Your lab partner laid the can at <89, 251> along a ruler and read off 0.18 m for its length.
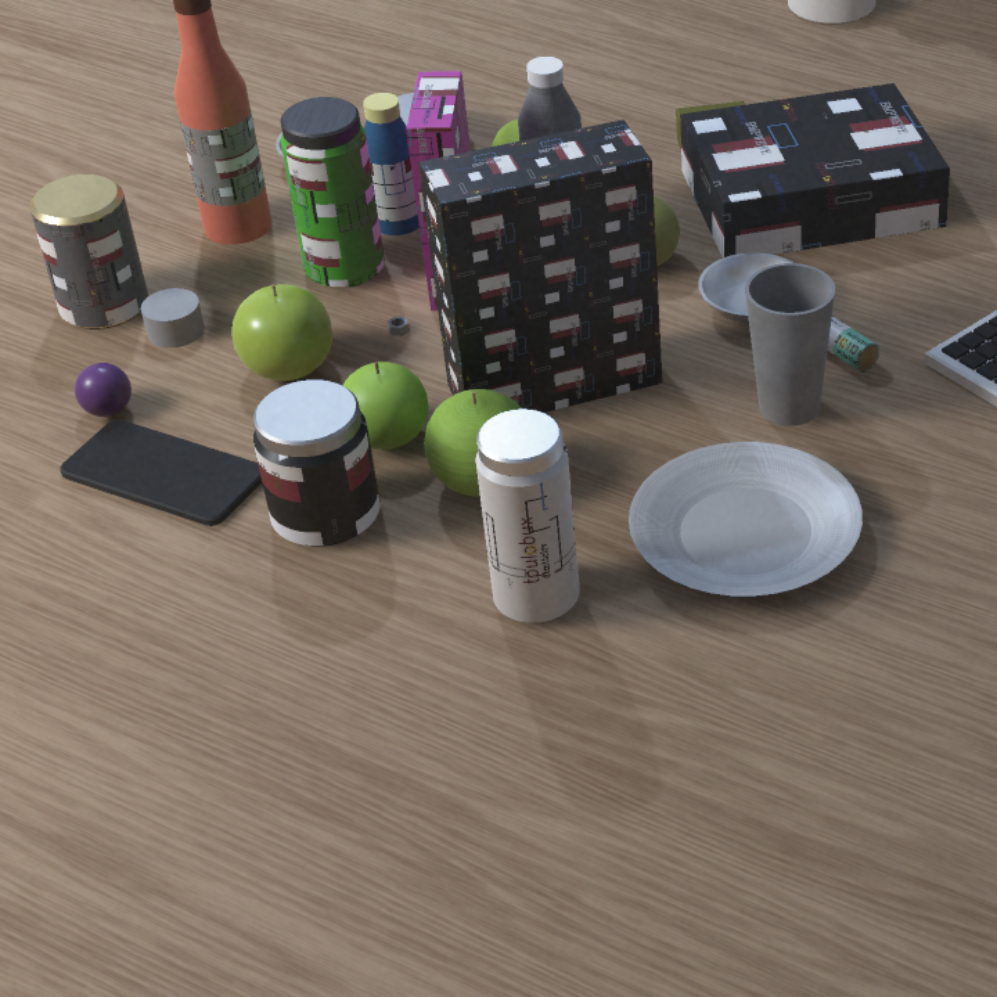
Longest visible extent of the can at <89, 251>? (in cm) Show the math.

True size ~ 18.0 cm (given)
No estimate is needed, so the answer is 18.0 cm.
